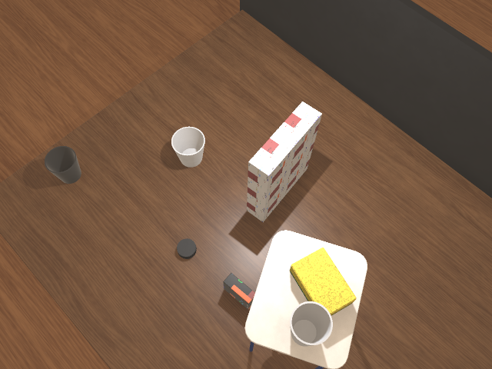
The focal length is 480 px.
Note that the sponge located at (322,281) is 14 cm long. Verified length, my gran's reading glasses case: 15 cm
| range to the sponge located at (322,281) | 107.8 cm |
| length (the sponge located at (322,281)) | 14 cm |
